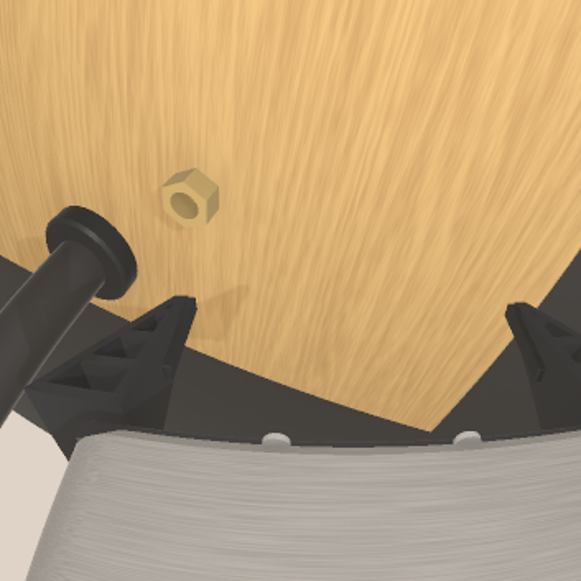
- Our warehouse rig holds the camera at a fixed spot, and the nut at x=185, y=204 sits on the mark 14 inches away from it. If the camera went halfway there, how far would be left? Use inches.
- 7 inches
